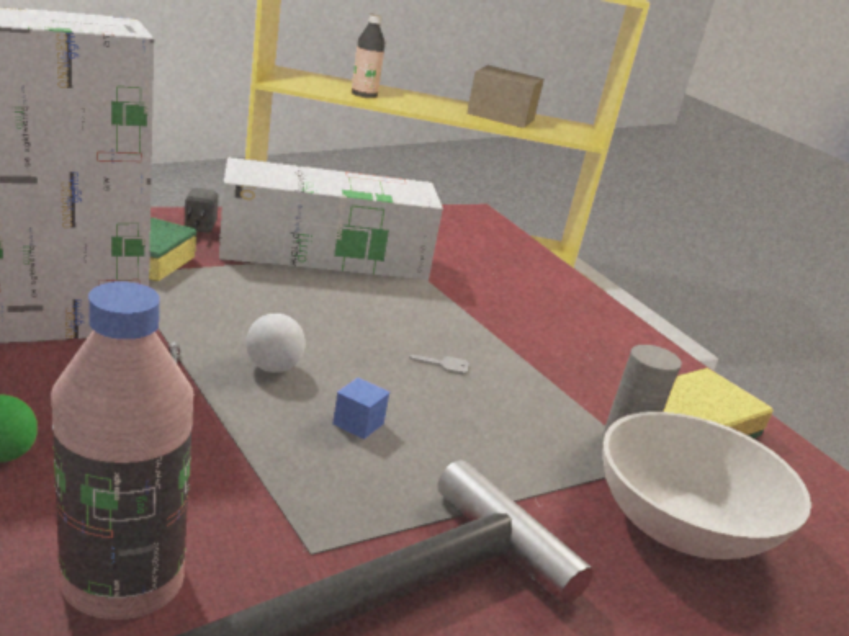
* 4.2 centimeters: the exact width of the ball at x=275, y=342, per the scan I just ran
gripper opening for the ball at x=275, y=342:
4.2 centimeters
